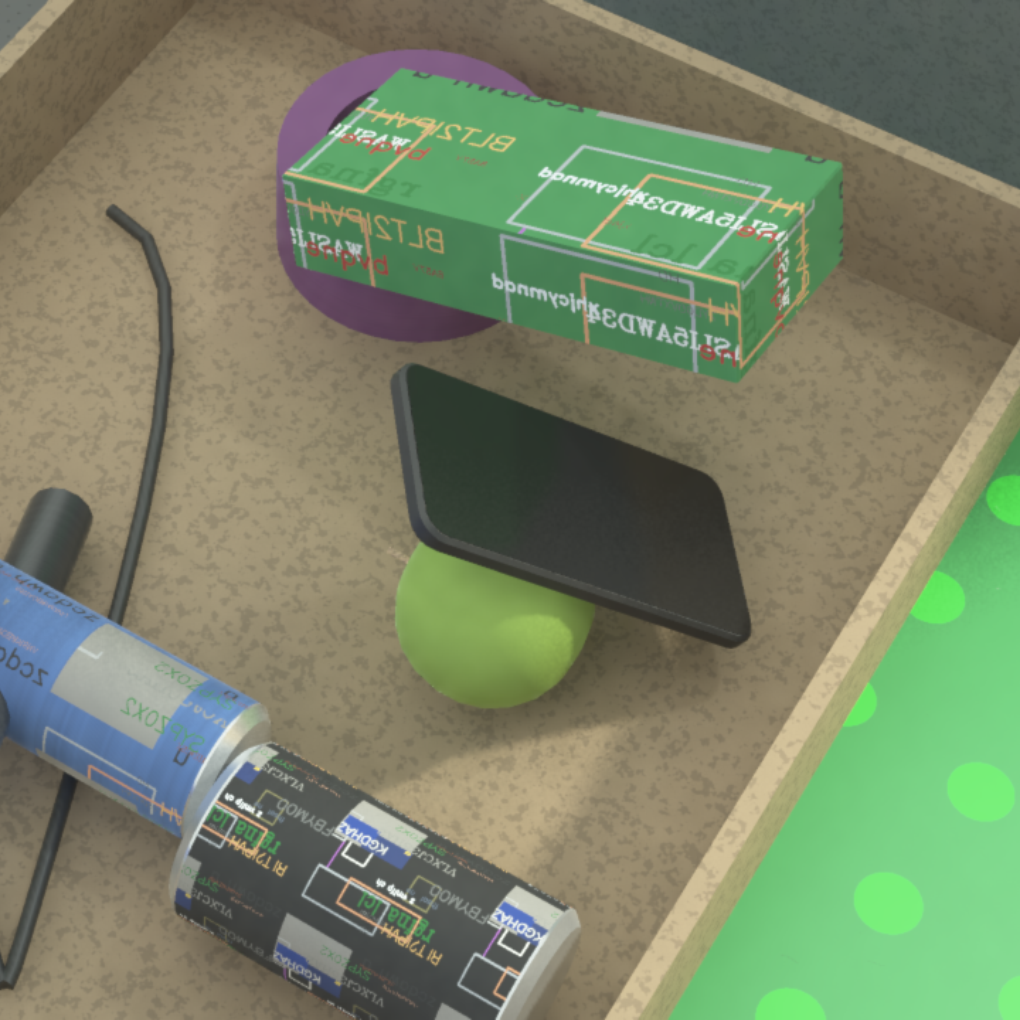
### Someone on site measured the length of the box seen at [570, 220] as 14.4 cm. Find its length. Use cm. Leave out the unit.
14.4

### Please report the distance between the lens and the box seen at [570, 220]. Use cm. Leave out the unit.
68.5

